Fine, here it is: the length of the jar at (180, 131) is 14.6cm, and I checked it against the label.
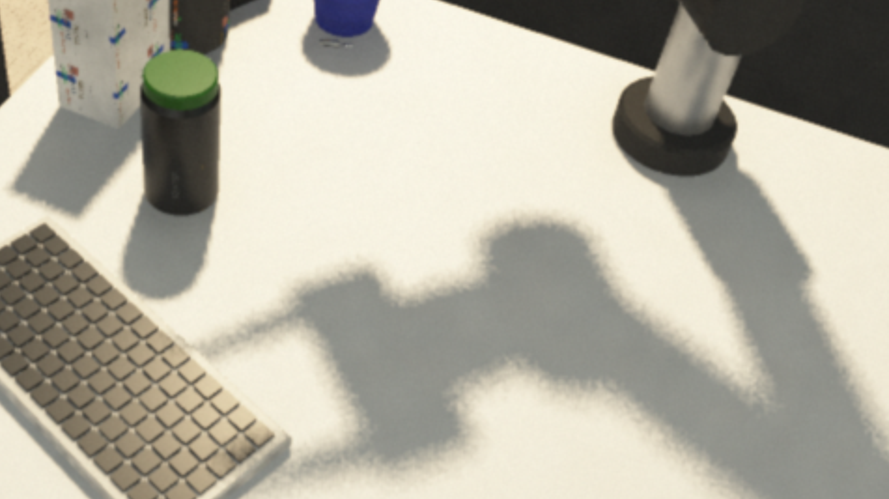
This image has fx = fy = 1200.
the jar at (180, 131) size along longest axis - 14.6cm
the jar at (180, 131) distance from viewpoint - 97.6cm
